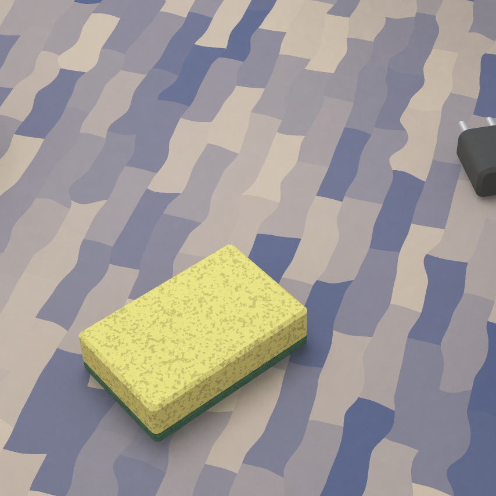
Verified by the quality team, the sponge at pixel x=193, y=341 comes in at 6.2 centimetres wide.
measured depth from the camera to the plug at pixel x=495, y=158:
64.1 centimetres
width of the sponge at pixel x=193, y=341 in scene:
6.2 centimetres
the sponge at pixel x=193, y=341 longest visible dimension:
9.3 centimetres
